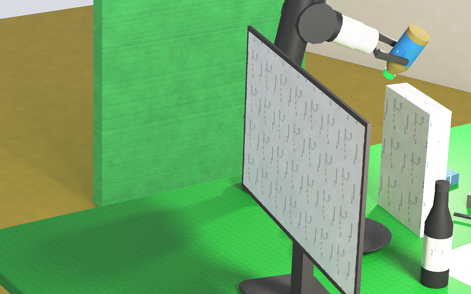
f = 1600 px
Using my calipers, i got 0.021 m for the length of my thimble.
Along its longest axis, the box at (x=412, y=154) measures 0.32 m.
